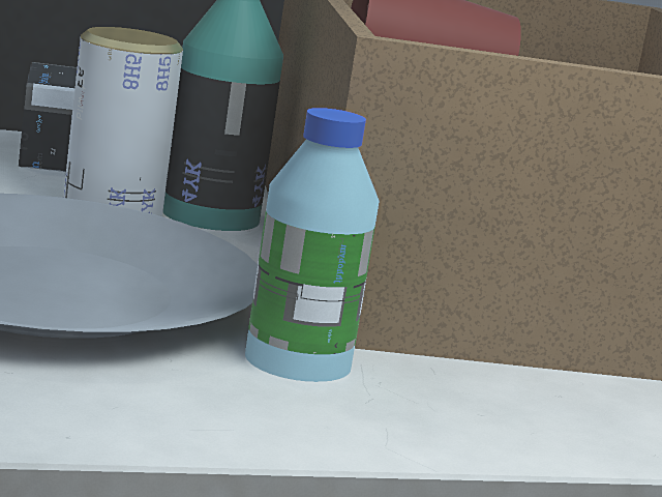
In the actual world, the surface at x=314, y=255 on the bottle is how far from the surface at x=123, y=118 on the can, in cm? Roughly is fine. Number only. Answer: 25
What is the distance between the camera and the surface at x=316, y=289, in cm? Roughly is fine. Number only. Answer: 75
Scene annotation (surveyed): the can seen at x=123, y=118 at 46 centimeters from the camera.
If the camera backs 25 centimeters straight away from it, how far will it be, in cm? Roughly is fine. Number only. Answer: 71
